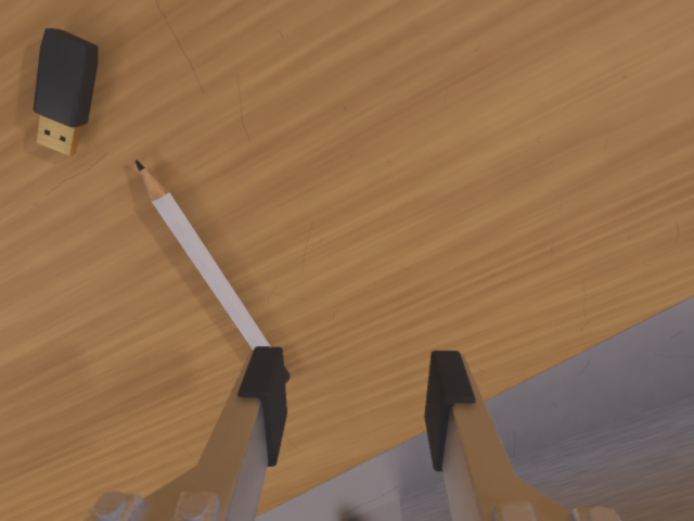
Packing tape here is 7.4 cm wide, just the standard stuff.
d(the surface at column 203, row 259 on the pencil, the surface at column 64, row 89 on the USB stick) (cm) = 7.5
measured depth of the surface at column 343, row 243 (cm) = 18.3
